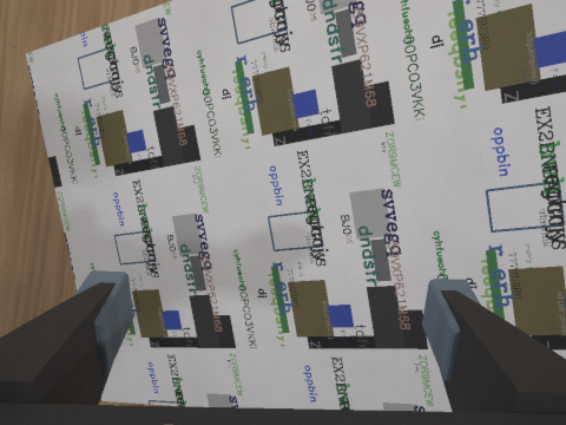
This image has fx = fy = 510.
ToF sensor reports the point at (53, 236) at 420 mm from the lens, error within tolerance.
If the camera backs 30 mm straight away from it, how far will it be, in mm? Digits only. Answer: 450
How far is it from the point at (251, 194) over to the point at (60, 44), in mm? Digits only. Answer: 191
